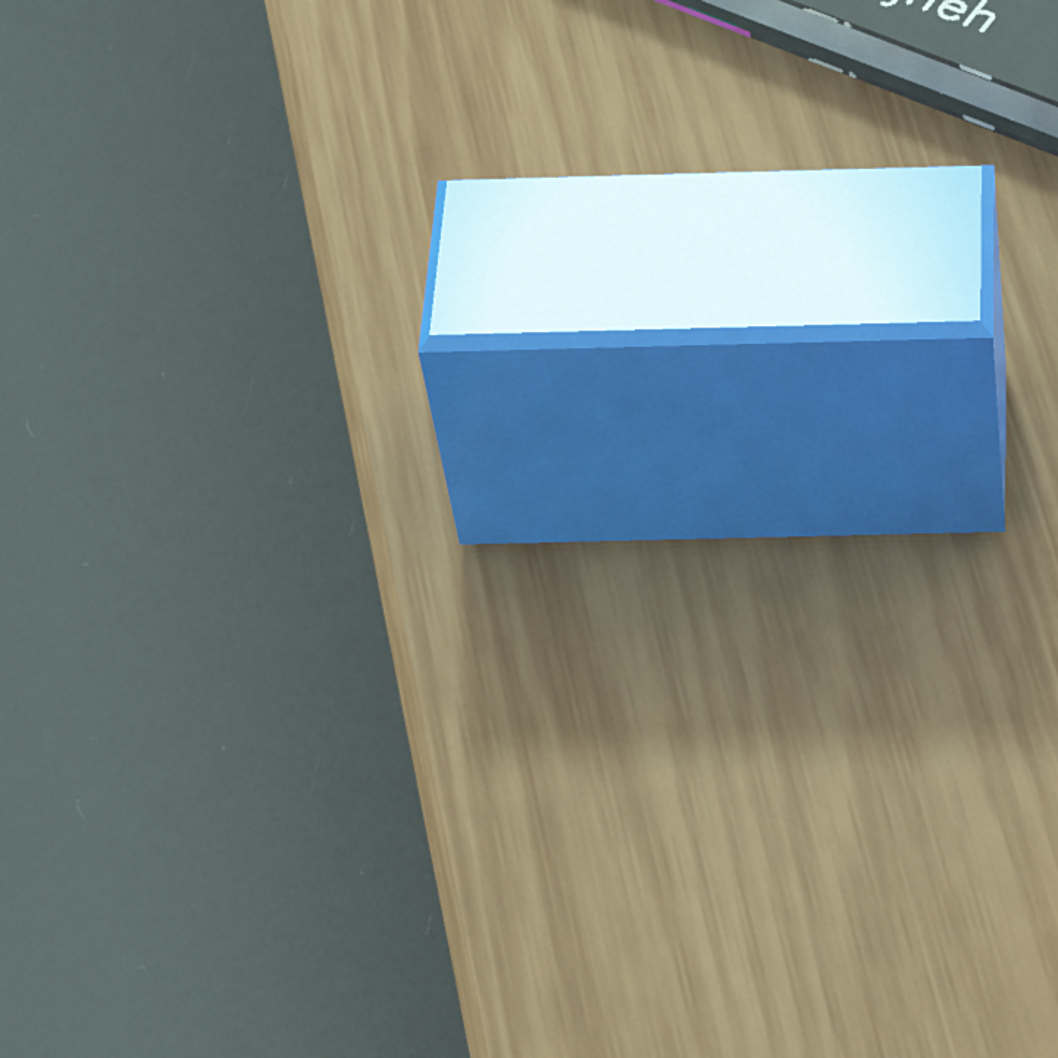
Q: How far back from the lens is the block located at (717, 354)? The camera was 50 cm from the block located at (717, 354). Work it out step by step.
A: Distance from the camera = 50.0 cm, as given
So the depth is 50.0 cm.
